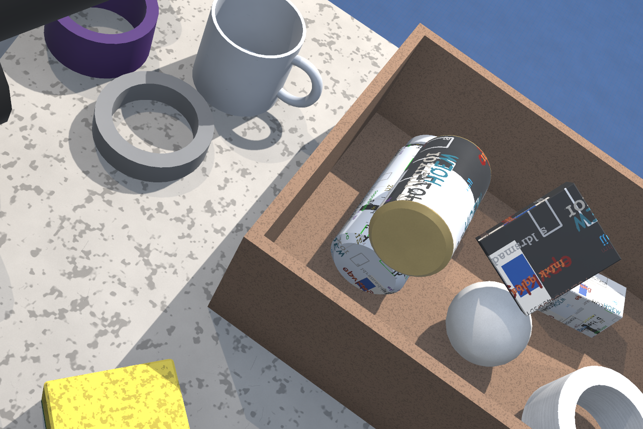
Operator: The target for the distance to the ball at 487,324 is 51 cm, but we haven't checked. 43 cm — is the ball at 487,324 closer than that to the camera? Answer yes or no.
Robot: no
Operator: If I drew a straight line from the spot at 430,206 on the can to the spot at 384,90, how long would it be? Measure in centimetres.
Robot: 18 cm
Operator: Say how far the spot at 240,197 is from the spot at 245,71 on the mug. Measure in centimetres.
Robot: 11 cm
